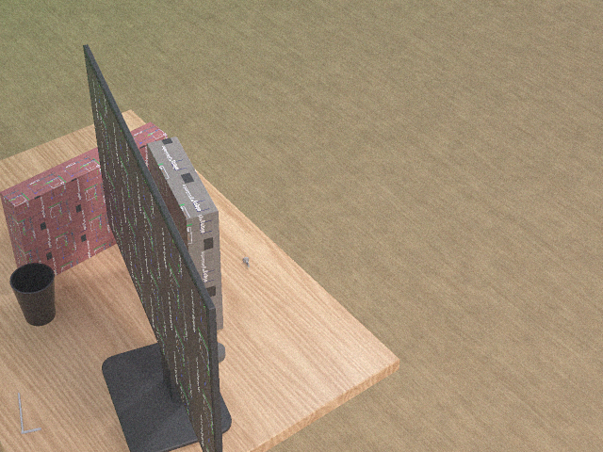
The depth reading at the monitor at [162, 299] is 4.6 feet.
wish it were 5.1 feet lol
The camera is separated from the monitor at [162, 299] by 4.6 feet.
